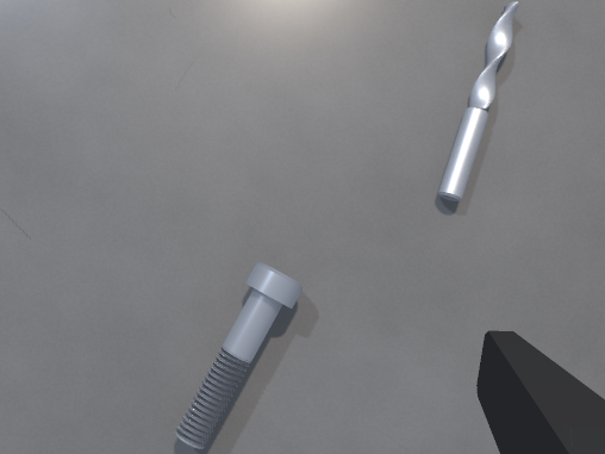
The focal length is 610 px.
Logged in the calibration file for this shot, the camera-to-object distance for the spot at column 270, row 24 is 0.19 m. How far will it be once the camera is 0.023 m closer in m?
0.167 m
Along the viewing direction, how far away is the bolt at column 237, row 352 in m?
0.169 m
